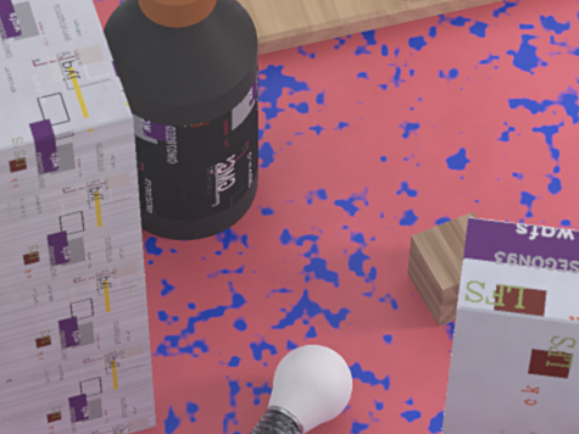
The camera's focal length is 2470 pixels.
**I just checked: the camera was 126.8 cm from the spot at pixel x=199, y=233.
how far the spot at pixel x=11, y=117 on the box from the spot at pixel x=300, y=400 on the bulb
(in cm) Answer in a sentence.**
Measured point to point, the spot at pixel x=11, y=117 on the box and the spot at pixel x=300, y=400 on the bulb are 25.5cm apart.

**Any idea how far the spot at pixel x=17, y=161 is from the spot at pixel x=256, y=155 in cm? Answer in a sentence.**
In the real scene, the spot at pixel x=17, y=161 and the spot at pixel x=256, y=155 are separated by 28cm, point to point.

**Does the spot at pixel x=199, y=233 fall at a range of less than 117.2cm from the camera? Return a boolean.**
false

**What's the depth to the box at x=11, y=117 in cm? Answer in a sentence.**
In camera coordinates, the box at x=11, y=117 has a depth of 99.6cm.

